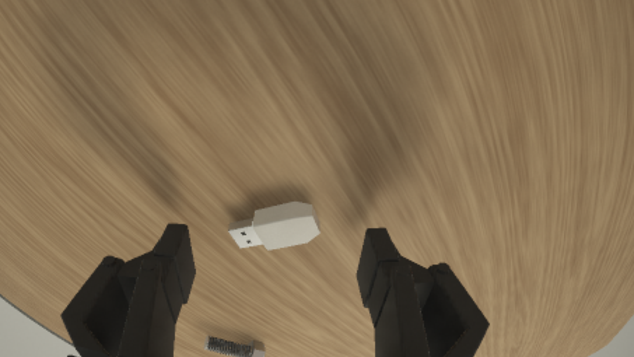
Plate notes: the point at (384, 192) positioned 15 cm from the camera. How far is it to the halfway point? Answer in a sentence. Going by the figure you gave, it's 7.5 cm.
